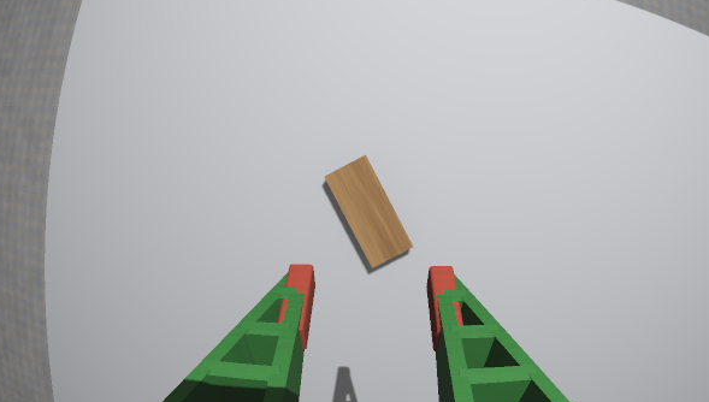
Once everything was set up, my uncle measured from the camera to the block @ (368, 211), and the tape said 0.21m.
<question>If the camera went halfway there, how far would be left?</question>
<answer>0.105m</answer>
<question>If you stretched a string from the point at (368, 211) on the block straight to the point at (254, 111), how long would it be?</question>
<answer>0.083m</answer>
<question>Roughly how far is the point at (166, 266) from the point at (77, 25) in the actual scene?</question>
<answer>0.173m</answer>
